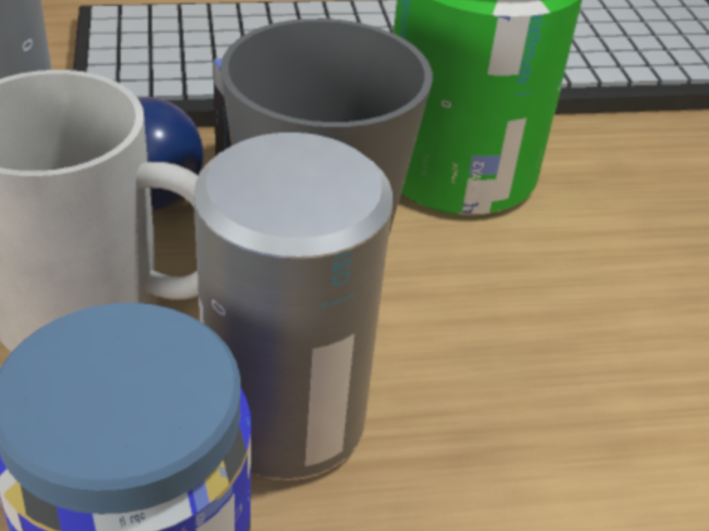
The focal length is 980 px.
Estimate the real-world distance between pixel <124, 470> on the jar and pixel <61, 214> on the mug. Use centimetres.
13.5 centimetres
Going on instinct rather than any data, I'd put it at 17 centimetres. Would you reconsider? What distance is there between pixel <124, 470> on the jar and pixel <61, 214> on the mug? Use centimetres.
13.5 centimetres
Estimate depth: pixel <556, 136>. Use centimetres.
57.8 centimetres
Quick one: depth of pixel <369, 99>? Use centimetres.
44 centimetres
